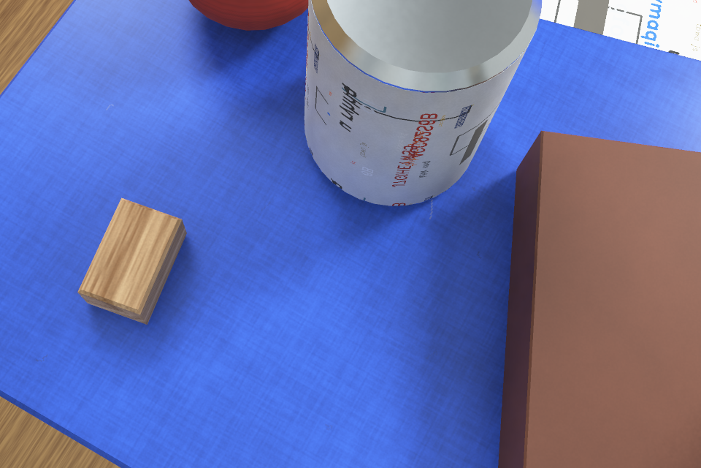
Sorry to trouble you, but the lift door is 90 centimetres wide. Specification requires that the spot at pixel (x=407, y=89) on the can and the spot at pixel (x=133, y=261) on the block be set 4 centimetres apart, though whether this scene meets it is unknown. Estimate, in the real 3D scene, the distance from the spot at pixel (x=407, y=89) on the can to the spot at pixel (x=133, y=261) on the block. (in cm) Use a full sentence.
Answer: Between the spot at pixel (x=407, y=89) on the can and the spot at pixel (x=133, y=261) on the block, the distance is 13.1 centimetres.
